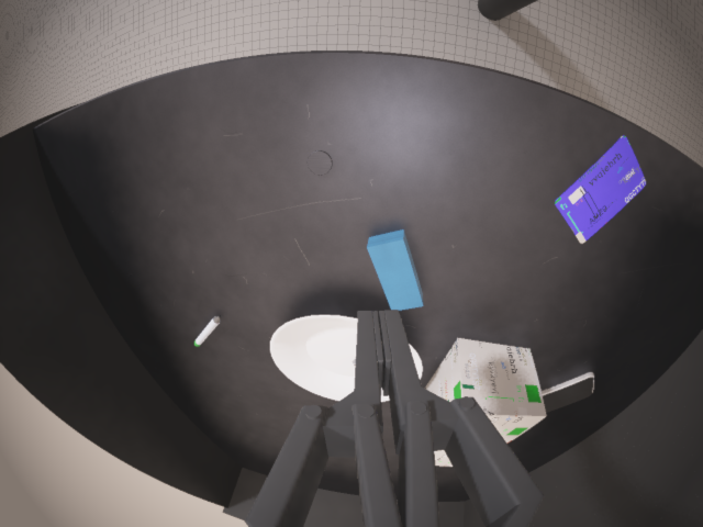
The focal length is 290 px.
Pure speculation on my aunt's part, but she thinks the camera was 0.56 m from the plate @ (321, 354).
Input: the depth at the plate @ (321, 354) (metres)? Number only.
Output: 0.329
